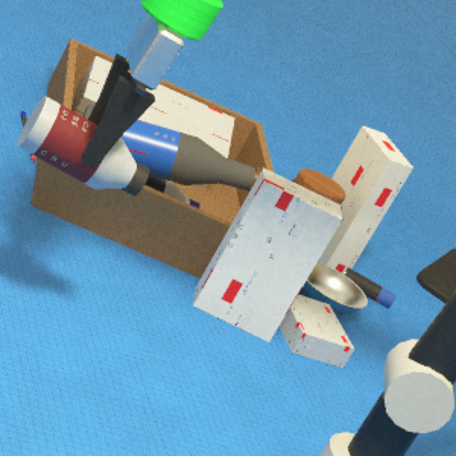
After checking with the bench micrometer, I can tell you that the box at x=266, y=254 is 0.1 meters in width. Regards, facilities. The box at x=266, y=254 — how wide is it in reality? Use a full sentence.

Edge to edge, the box at x=266, y=254 spans 0.1 meters.

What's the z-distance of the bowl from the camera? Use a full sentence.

The depth of the bowl is 1.72 meters.

